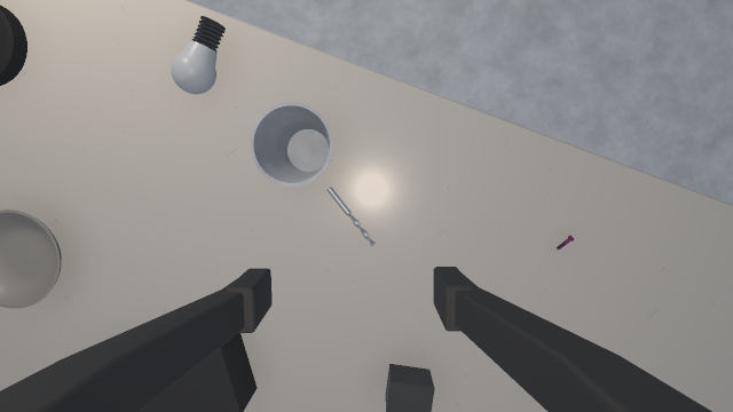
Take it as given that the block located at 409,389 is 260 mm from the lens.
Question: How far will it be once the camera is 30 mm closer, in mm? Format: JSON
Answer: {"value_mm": 230}

